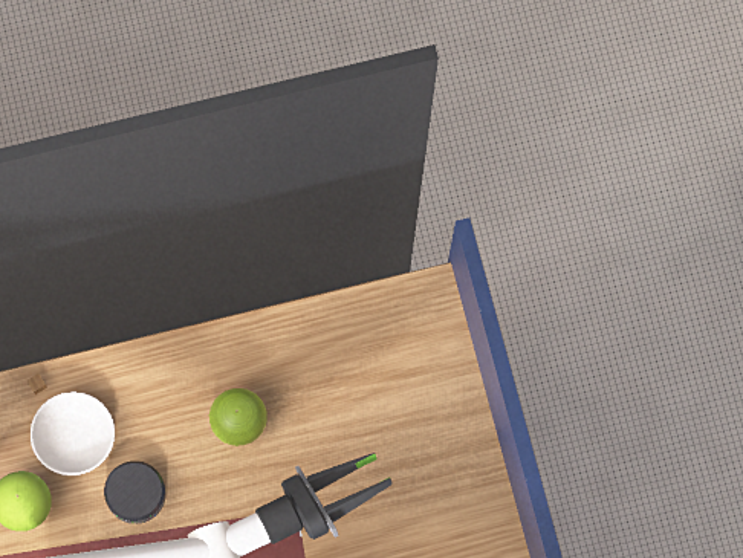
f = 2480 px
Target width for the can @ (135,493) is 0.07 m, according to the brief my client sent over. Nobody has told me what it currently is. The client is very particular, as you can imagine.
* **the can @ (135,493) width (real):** 0.09 m
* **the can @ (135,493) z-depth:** 3.45 m
